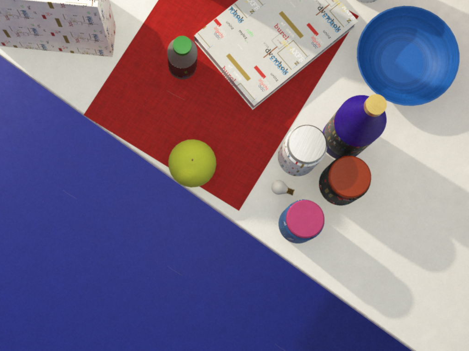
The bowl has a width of 0.17 metres.
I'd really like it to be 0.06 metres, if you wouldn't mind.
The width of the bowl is 0.17 metres.
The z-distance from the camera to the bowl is 1.73 metres.
